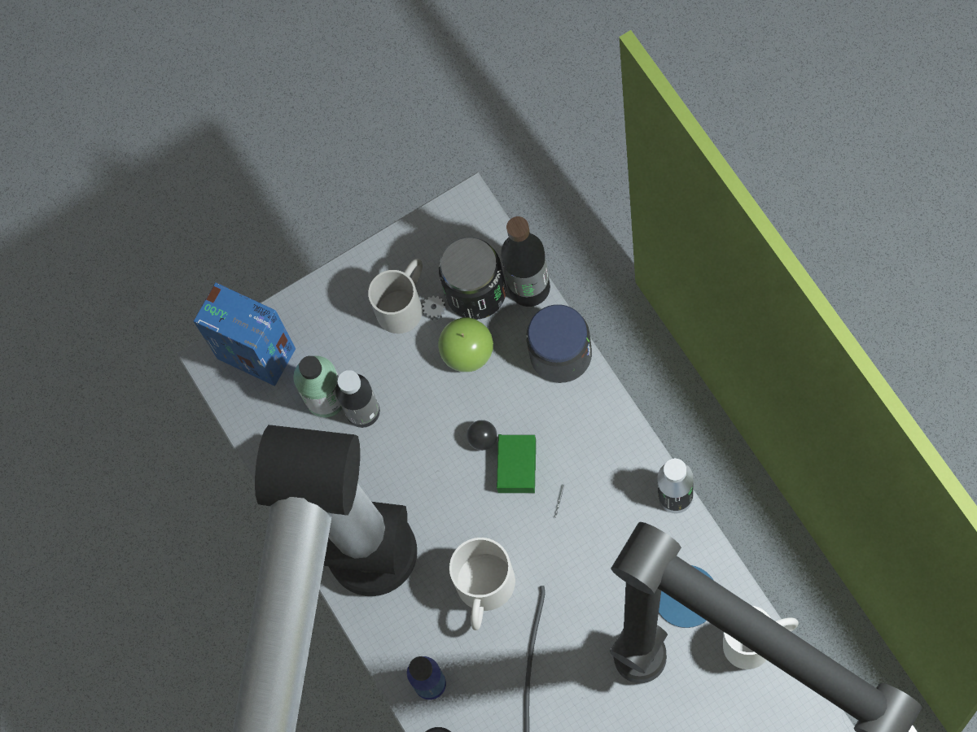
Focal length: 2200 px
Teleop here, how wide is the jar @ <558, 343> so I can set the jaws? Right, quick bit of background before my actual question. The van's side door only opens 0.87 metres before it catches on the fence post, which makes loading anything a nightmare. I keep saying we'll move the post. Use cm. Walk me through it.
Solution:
Depth ≈ 303.0 cm
Endpoints: (529, 349), (589, 337)
Apparent size = √((589 − 529)² + (349 − 337)²) = 61 px
Real size = depth × apparent size ÷ focal length = 303.0 × 61 ÷ 2200 = 8.4 cm
